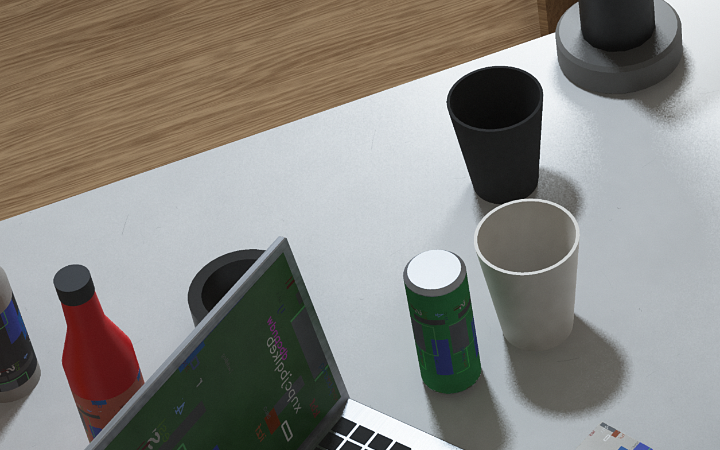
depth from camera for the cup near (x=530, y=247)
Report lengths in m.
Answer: 1.99 metres
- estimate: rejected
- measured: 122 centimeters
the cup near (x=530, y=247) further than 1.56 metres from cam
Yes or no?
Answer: no
